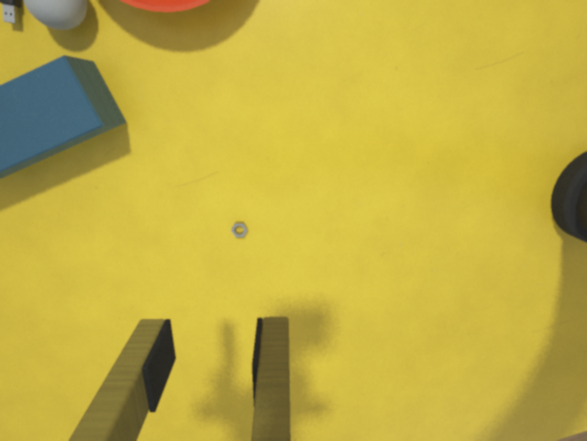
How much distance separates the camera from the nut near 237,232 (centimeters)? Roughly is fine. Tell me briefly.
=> Close to 35 cm.
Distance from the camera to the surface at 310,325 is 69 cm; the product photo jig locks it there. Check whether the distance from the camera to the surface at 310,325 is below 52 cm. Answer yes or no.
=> no
